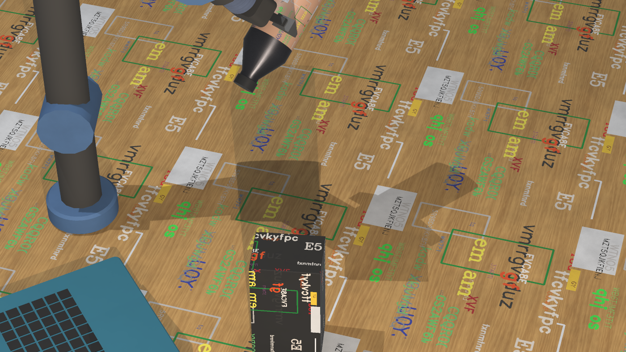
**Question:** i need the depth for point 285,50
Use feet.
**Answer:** 6.7 feet

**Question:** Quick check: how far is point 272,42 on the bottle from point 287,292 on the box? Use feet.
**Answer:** 1.1 feet

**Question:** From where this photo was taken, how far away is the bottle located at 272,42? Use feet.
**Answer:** 6.6 feet

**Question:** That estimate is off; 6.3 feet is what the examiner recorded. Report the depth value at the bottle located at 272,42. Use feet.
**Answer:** 6.3 feet

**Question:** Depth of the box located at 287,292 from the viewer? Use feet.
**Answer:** 6.2 feet

